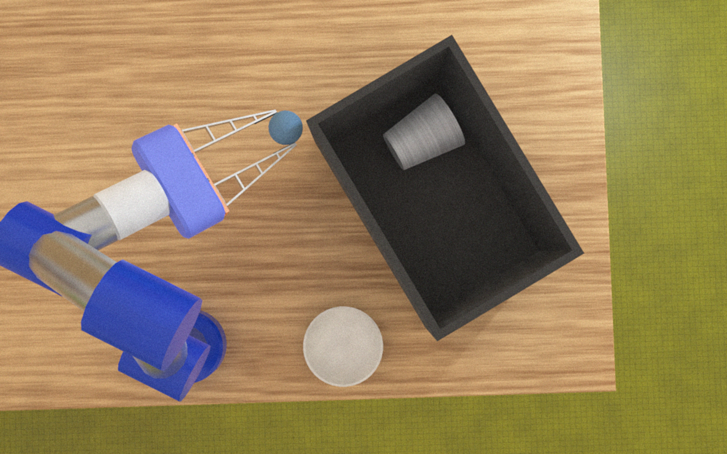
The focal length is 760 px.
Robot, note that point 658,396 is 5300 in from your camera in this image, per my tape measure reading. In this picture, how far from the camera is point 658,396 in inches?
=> About 69.9 in, going by the photo. Is 5300 in a typo?
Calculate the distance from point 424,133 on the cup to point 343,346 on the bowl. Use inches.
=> 12.3 in
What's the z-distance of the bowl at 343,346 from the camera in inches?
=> 41.1 in
